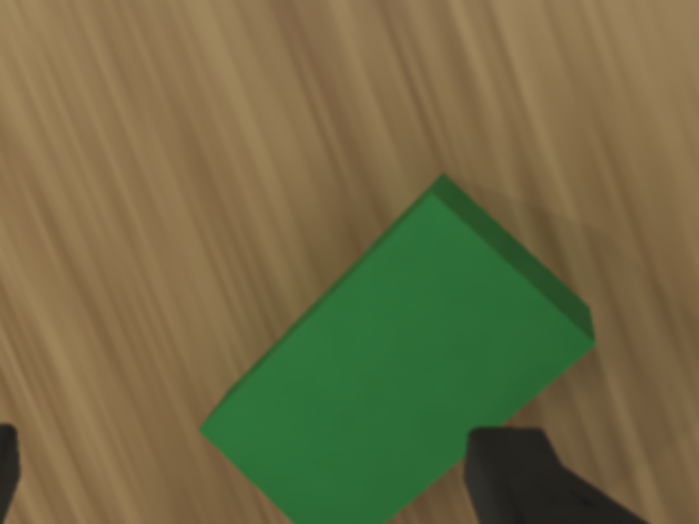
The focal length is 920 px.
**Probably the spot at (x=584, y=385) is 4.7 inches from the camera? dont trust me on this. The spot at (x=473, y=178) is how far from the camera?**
about 5.8 inches

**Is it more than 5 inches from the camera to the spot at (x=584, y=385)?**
yep

